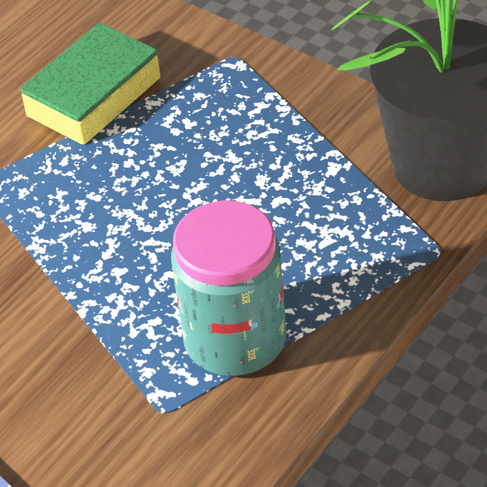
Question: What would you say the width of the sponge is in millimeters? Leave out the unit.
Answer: 79

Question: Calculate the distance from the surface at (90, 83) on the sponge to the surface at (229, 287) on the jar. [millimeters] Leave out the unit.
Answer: 345

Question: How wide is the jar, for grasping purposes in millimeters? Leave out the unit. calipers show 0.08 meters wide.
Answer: 80

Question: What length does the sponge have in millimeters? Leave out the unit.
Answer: 117

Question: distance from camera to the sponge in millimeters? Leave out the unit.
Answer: 1433

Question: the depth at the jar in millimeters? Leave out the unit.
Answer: 1169

